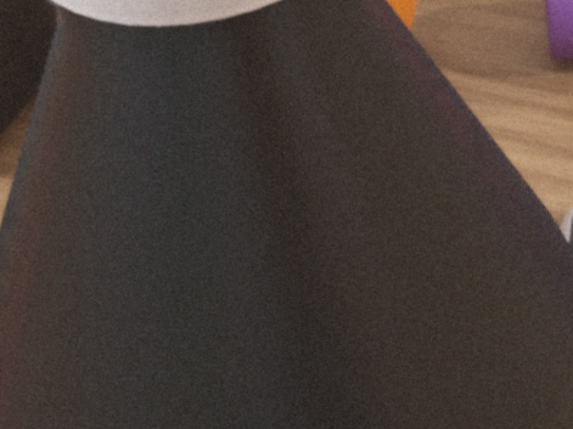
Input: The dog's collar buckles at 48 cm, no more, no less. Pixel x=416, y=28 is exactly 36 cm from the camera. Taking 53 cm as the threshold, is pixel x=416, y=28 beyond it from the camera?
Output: no
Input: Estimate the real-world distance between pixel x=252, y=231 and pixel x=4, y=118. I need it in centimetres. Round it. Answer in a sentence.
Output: I get 22 cm.
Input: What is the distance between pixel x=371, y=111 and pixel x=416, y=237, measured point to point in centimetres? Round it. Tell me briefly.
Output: 1 cm
